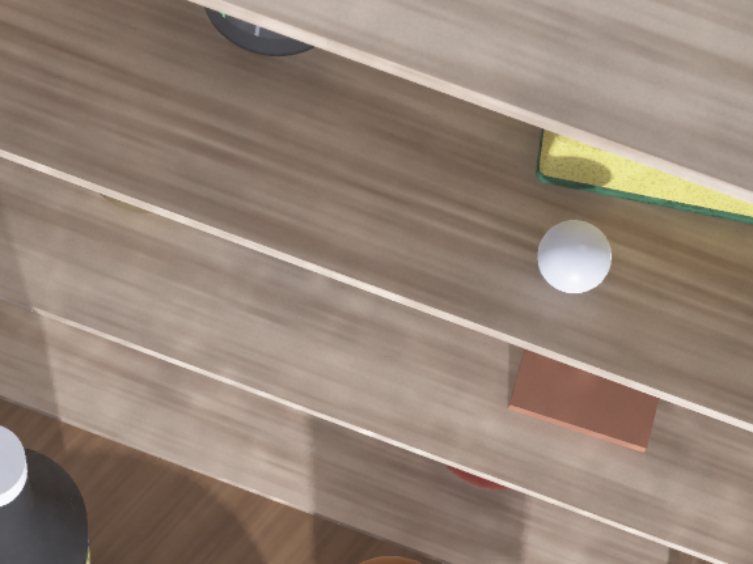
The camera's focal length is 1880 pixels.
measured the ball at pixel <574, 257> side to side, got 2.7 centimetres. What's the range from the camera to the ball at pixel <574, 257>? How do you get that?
Real span ≈ 2.7 cm (your figure)
Edge pixels: (537, 256), (610, 256)
Span in pixels = 610 − 537 = 73 px
Distance = focal length × real span ÷ span in pixels = 1880 × 2.7 ÷ 73 = 69.5 cm
